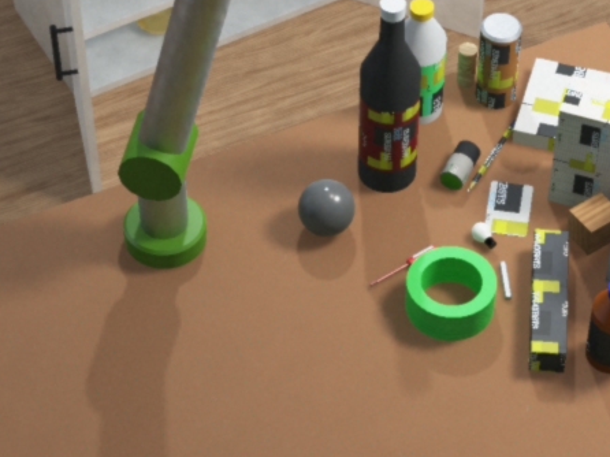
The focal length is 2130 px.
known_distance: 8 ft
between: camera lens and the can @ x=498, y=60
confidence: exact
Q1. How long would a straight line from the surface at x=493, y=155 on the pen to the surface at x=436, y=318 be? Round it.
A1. 1 ft.

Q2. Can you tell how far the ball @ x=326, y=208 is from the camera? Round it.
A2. 8 ft.

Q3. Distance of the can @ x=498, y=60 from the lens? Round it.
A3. 8 ft.

